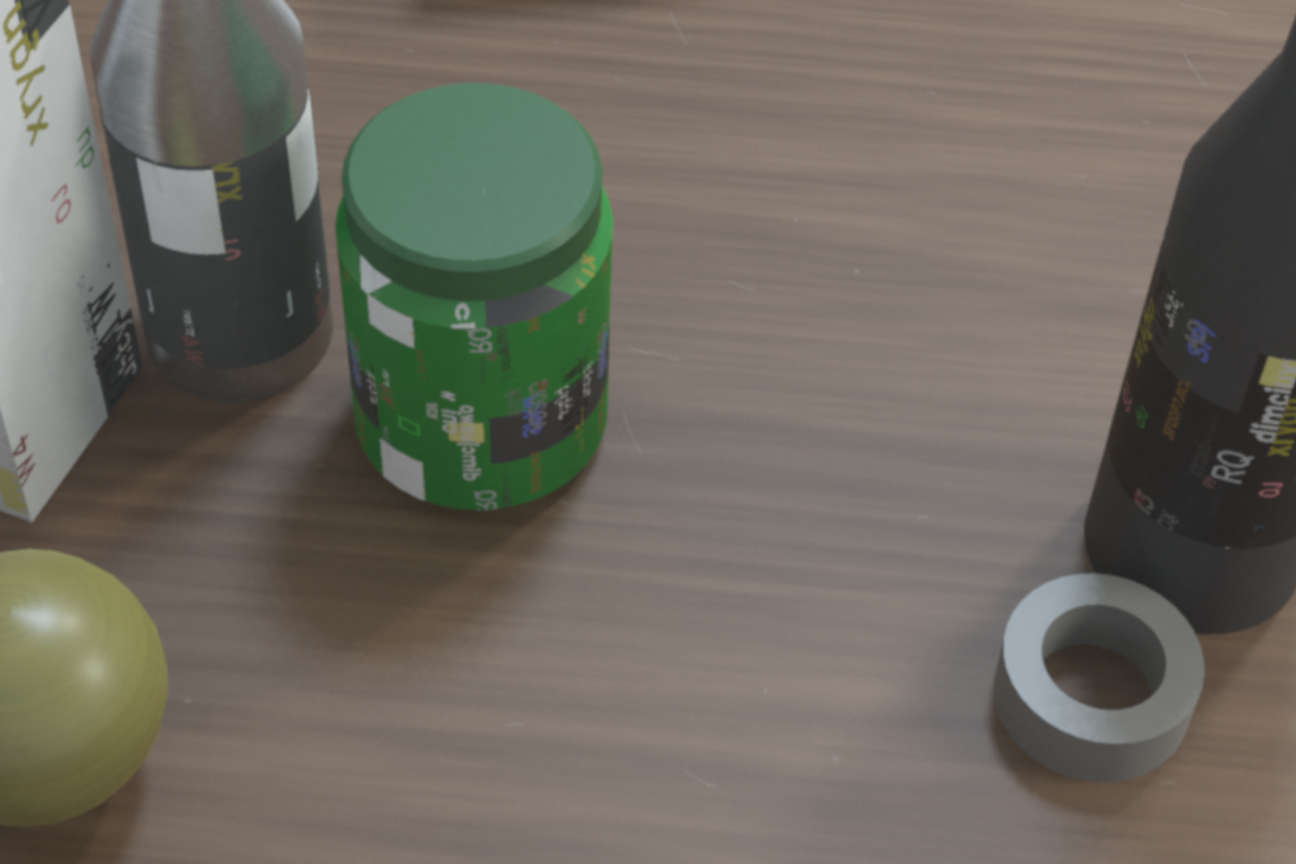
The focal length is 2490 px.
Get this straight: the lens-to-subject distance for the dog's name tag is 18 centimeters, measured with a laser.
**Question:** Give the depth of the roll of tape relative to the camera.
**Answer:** I'd estimate 65.3 centimeters.

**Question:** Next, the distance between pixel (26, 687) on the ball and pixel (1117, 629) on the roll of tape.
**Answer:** 27.8 centimeters or so.

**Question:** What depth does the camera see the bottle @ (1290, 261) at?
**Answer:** About 55.6 centimeters.

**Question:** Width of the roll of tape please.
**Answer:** Around 5 centimeters, I'd say.

